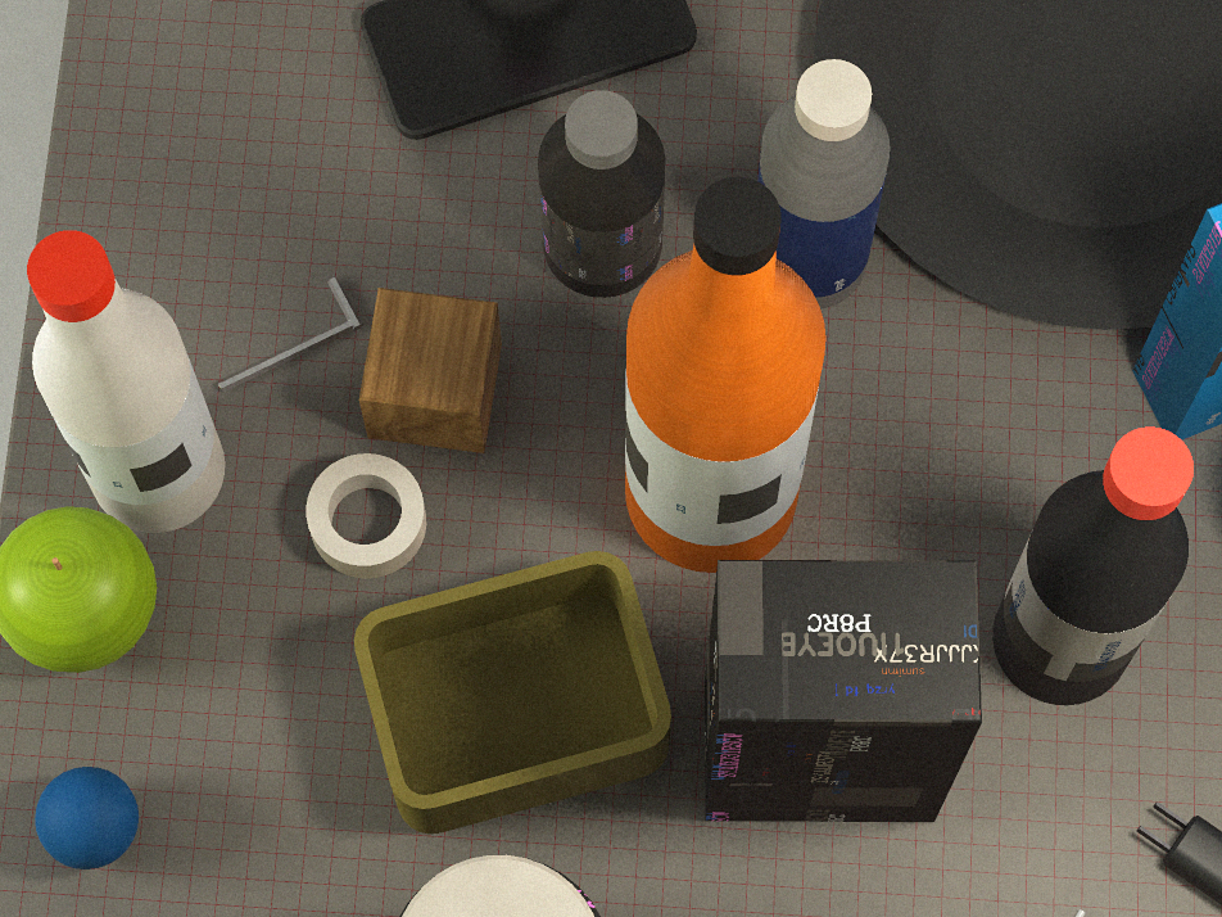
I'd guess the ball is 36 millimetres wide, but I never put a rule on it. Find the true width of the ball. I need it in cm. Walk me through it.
Distance from the camera ≈ 125.0 cm
Edge pixels: (35, 818), (137, 818)
Span in pixels = 137 − 35 = 102 px
Focal length ≈ 3020 px
True span = distance from the camera × span in pixels ÷ focal length = 125.0 × 102 ÷ 3020 = 4.2 cm
